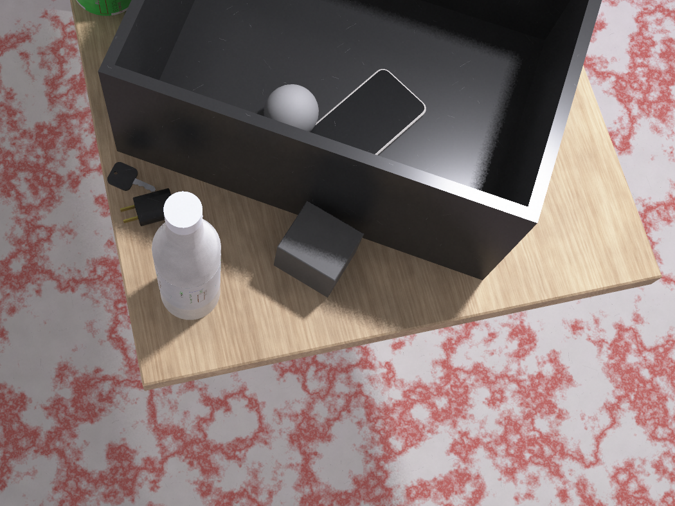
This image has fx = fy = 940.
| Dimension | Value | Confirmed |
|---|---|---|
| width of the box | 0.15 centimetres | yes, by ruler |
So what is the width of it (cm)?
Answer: It looks closer to 7 centimetres, so I'd double-check that 0.15 centimetres.
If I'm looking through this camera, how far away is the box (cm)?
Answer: 90 centimetres.
